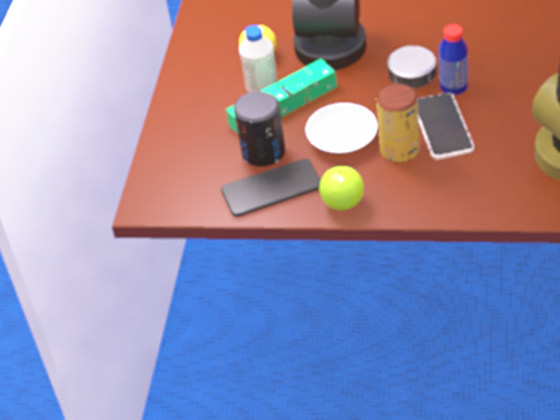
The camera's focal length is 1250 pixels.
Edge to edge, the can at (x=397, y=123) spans 0.06 metres.
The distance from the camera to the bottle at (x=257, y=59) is 2.16 metres.
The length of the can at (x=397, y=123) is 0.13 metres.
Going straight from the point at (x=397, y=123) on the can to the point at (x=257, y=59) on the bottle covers 0.3 metres.
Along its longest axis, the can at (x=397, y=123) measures 0.13 metres.
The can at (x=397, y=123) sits 2.01 metres from the camera.
